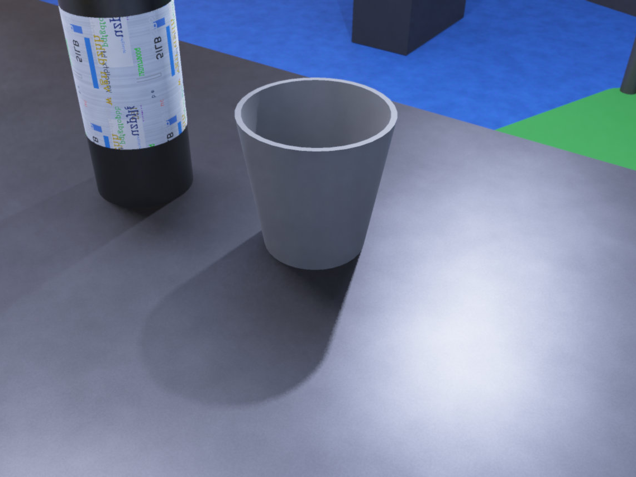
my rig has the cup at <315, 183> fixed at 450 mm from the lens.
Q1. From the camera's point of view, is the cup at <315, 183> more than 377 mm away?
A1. yes

